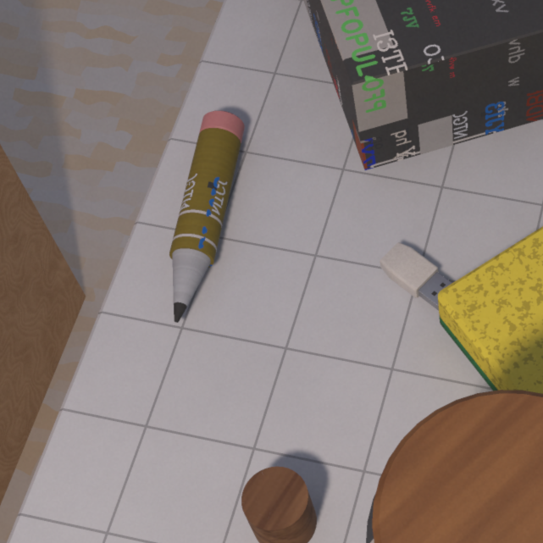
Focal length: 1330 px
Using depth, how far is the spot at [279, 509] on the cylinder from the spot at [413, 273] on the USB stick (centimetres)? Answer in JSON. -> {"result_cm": 12}
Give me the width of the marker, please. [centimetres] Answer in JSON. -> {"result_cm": 1.8}
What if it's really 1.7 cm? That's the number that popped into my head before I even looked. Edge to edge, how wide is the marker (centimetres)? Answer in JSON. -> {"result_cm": 1.8}
